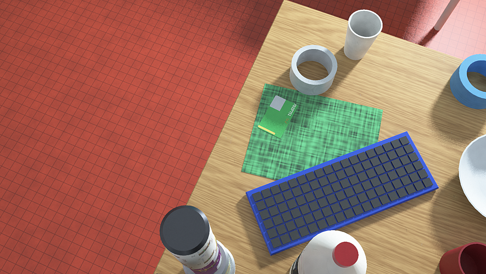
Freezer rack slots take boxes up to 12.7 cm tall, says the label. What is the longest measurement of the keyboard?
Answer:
35.8 cm
